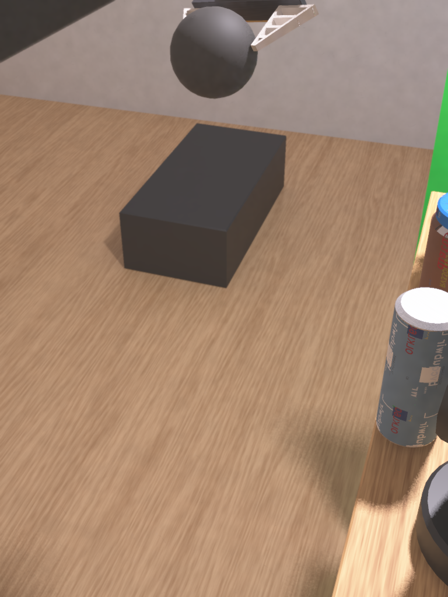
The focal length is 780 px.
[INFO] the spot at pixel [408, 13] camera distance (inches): 114
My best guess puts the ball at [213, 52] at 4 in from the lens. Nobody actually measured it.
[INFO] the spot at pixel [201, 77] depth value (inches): 25
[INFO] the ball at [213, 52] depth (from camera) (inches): 24
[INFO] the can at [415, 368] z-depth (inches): 24
